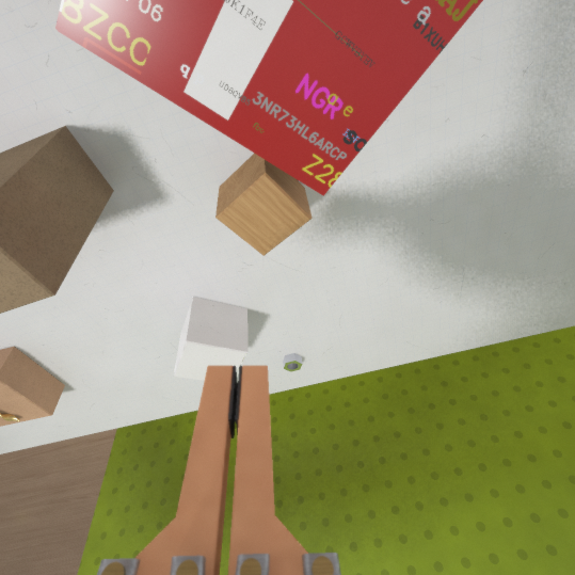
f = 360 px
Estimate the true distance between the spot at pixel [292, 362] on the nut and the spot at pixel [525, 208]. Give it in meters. Around 0.216 meters, point to point.
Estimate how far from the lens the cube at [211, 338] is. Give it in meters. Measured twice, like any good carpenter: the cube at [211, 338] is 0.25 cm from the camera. I think there's been a mix-up: it looks like 0.25 meters, not 0.25 cm.
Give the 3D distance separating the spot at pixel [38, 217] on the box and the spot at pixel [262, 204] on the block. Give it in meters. Approximately 0.098 meters.
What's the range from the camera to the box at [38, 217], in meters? That's 0.147 meters.
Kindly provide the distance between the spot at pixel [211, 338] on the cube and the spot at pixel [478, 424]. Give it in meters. About 0.504 meters.
